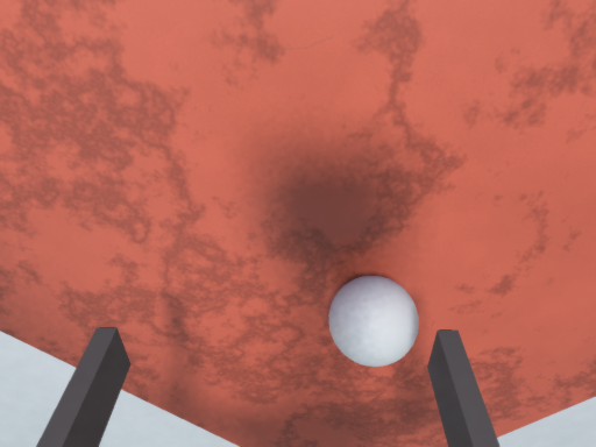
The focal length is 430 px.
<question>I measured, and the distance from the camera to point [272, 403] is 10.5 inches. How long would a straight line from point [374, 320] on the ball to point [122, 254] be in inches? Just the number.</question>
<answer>4.6</answer>
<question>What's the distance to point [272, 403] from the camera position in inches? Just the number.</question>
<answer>10.5</answer>
